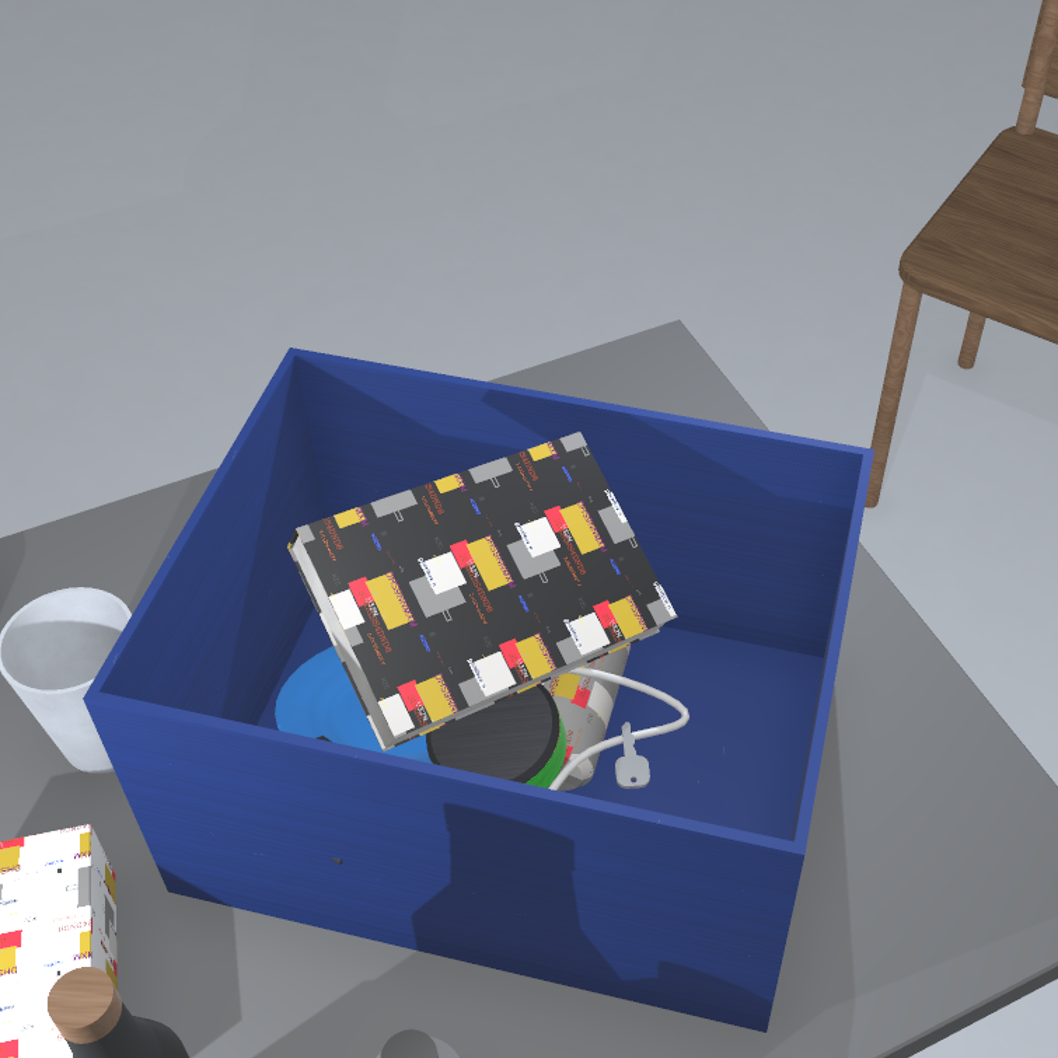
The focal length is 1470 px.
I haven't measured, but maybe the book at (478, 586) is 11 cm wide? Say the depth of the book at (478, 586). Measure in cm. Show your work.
Real span: about 13.8 cm
Edges: (438, 480), (528, 688)
Span in the image = sqrt((528 - 438)^2 + (688 - 480)^2) = 227 px
Distance from the camera = focal length * real span / span in the image = 1470 * 13.8 / 227 = 89.4 cm
